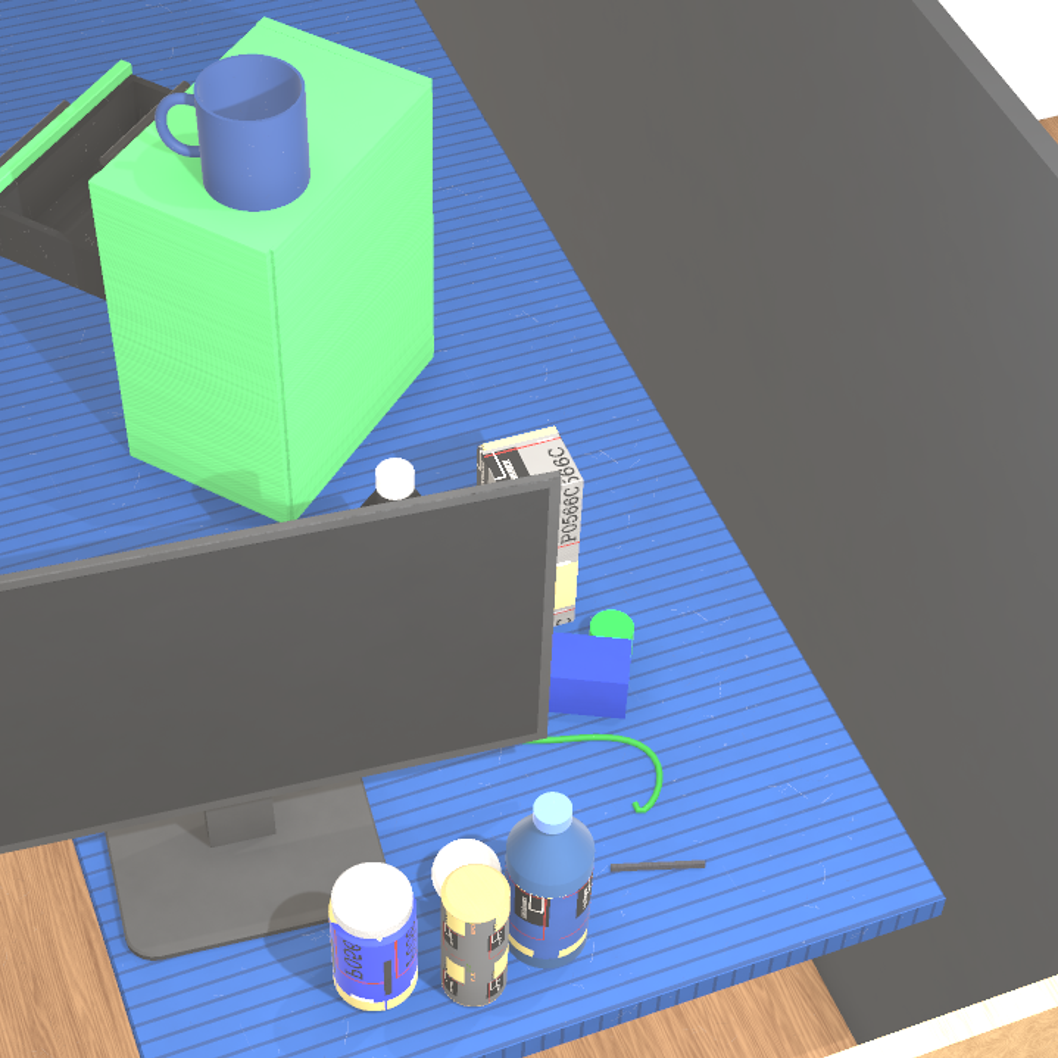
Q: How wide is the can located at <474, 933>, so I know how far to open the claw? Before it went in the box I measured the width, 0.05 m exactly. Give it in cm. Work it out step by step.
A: True size ~ 5.0 cm (from the question)
Answer: 5.0 cm
